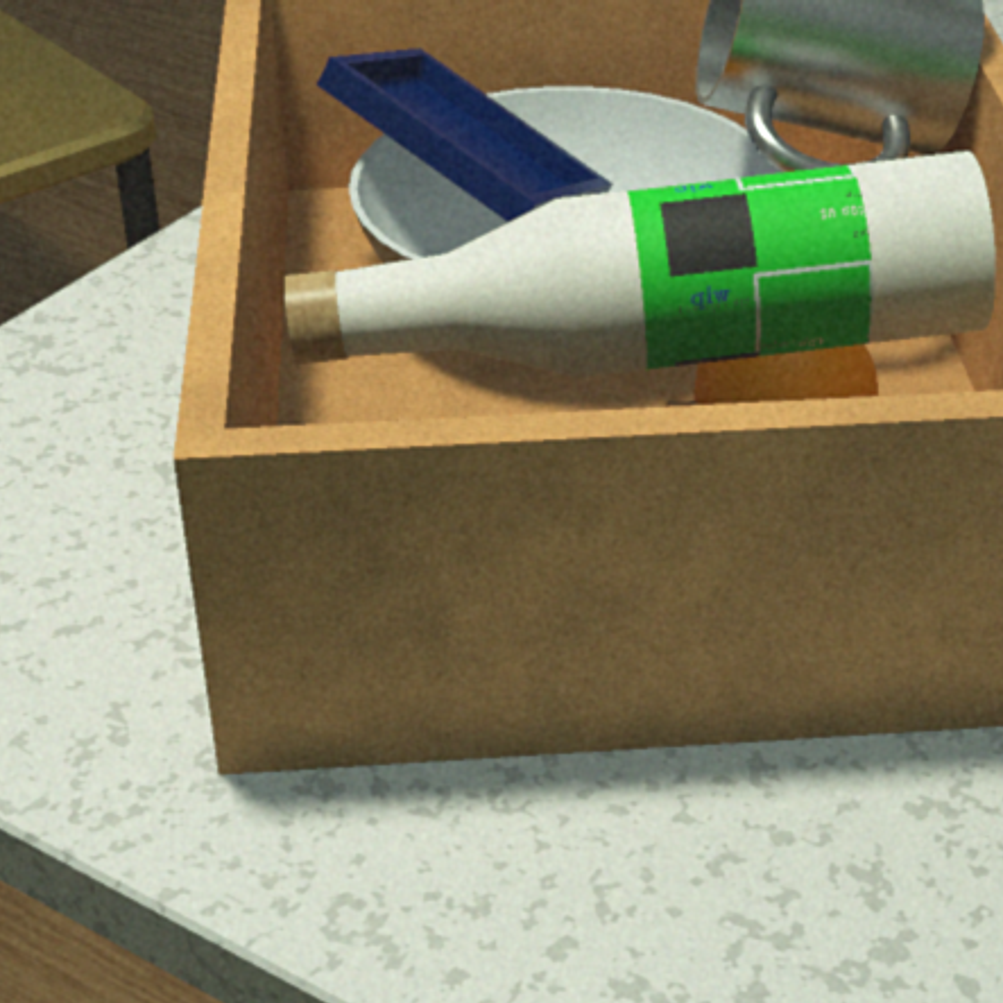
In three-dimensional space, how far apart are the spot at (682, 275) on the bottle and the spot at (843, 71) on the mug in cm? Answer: ~15.3 centimeters
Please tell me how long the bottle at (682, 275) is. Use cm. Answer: ~23.1 centimeters
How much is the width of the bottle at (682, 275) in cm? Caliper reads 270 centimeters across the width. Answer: About 5.9 centimeters, going by the photo. Is 270 centimeters a typo?
